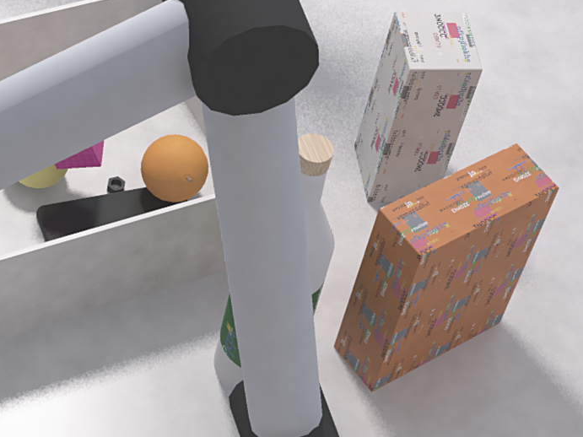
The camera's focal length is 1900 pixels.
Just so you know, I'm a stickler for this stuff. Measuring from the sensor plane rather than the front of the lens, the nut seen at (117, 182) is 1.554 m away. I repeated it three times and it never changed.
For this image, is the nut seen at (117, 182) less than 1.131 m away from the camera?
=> no
